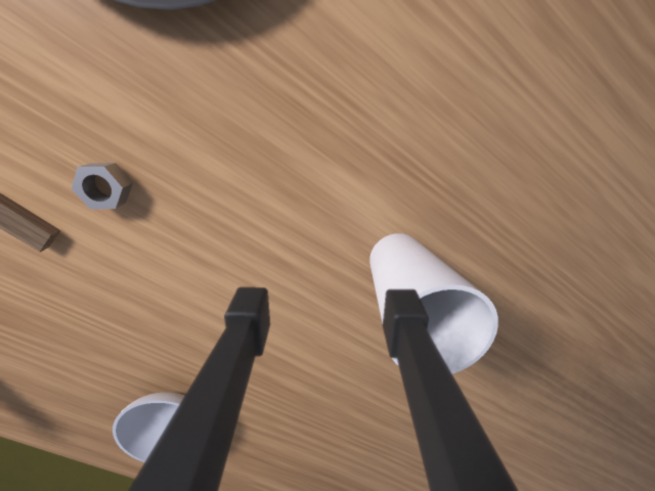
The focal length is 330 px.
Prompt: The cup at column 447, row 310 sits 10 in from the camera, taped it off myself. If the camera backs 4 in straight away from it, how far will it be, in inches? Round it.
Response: It works out to 14 in.

